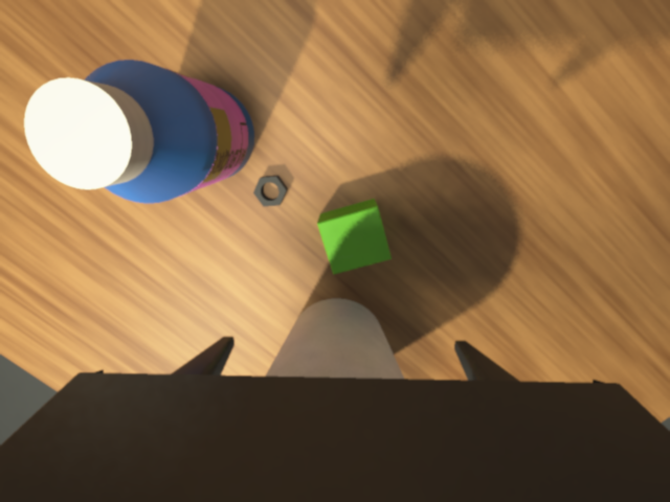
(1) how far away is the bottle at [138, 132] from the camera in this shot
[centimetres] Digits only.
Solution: 11.2
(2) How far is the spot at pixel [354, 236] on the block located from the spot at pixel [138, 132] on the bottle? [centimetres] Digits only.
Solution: 11.5
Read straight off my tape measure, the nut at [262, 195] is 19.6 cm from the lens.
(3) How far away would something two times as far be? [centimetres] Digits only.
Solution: 39.2
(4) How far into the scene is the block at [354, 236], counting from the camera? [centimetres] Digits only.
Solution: 18.3
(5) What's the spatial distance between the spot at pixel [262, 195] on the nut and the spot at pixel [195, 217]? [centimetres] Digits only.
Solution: 4.1
